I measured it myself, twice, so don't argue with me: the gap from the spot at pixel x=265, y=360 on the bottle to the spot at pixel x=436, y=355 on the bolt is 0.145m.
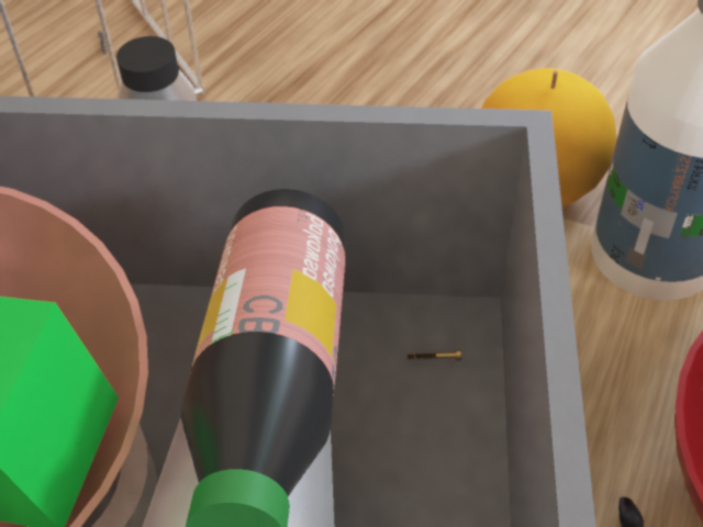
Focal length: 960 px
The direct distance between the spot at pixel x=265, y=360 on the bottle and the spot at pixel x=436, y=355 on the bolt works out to 0.145m.
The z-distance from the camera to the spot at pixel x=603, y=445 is 0.37m.
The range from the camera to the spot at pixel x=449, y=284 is 0.41m.
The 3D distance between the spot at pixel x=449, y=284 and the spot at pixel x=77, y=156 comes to 0.161m.
